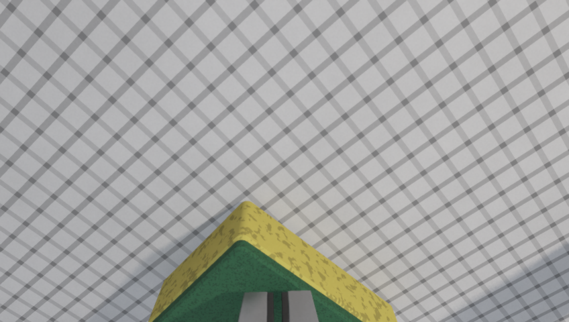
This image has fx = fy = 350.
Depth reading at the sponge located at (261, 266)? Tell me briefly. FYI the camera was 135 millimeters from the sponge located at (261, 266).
The stated value is 135 millimeters.

